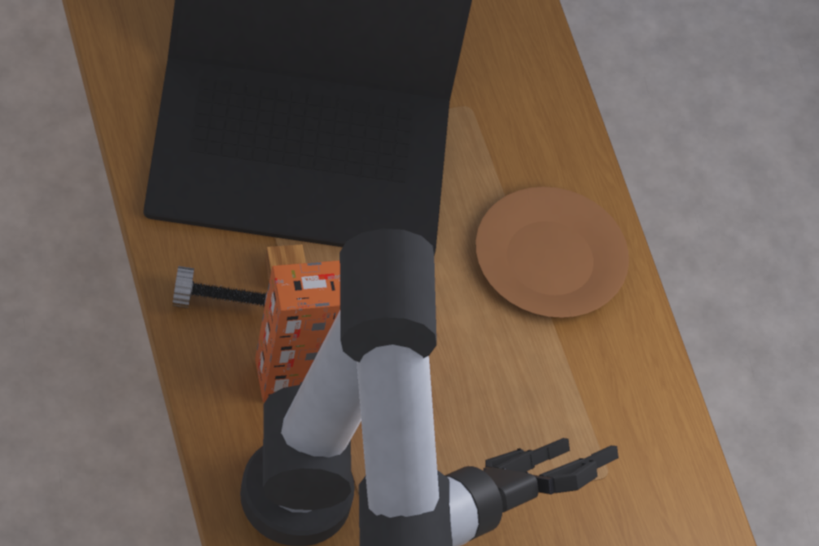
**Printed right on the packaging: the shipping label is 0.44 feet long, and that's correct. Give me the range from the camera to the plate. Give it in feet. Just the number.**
11

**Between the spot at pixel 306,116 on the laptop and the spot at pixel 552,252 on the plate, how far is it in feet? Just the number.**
1

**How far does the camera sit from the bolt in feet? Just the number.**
11

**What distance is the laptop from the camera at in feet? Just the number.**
12

